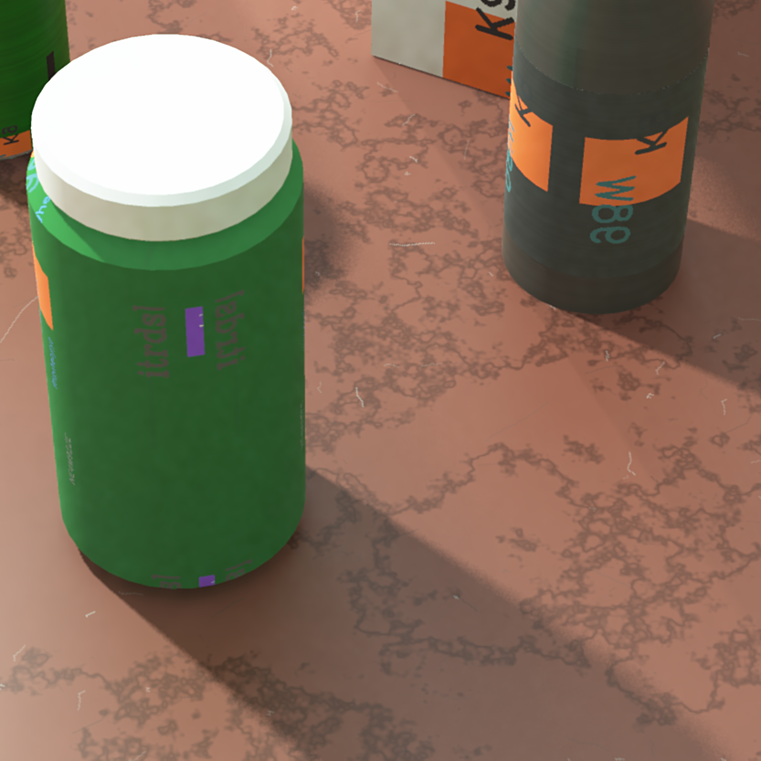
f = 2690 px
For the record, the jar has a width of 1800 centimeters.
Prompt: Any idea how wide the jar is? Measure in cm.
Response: About 6.6 centimeters, going by the photo. Is 1800 centimeters a typo?

